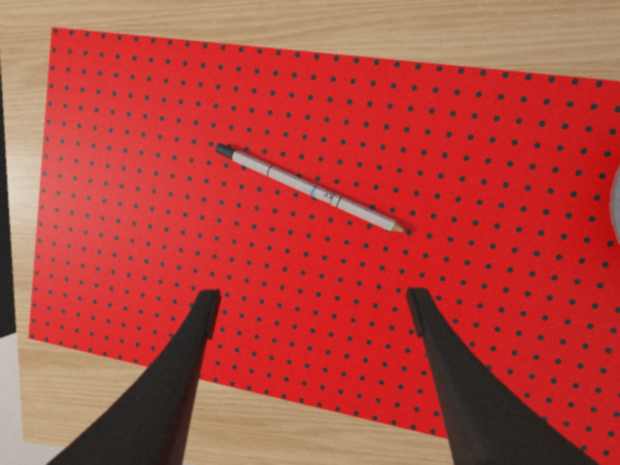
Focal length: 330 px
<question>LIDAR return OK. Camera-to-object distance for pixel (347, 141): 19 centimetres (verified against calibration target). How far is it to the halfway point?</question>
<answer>9.5 centimetres</answer>
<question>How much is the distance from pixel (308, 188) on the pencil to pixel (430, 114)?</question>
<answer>Roughly 7.8 centimetres</answer>
